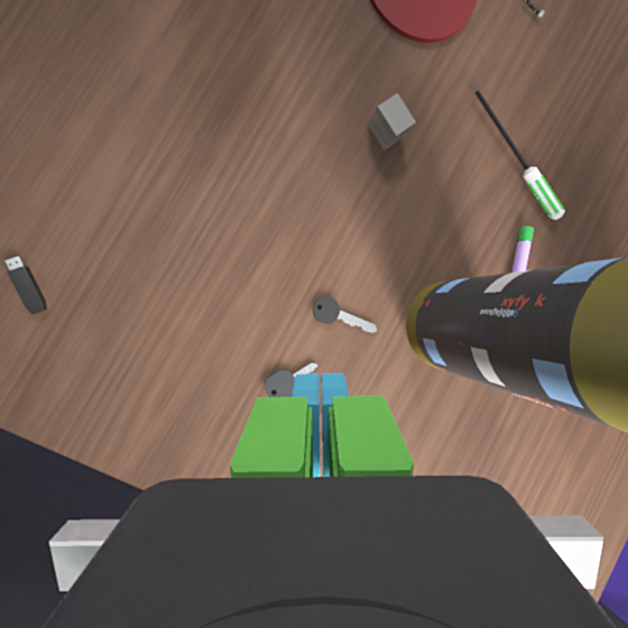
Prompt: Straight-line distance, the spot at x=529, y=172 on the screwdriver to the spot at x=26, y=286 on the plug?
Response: 368 mm

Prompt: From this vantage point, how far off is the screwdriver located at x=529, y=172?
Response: 258 mm

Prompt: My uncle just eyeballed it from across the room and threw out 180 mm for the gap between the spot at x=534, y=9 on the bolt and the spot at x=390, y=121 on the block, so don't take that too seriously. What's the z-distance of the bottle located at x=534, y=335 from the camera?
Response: 136 mm

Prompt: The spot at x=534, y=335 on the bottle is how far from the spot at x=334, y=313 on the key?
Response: 128 mm

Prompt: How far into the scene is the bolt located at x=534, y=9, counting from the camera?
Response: 262 mm

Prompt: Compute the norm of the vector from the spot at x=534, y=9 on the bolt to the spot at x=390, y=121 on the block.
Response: 174 mm

